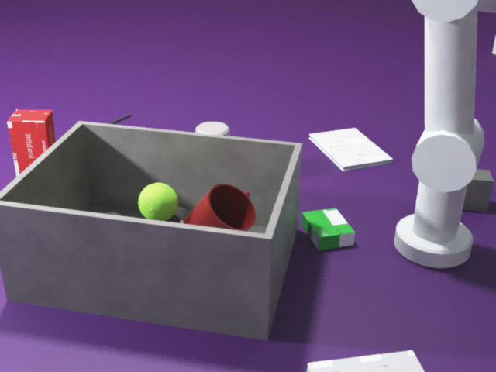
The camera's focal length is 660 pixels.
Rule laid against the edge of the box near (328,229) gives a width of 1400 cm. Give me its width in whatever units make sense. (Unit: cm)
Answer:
It looks closer to 7.4 cm, so I'd double-check that 1400 cm.
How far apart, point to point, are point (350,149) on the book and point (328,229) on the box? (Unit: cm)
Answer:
About 37 cm
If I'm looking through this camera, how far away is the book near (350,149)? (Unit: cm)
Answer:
About 146.1 cm
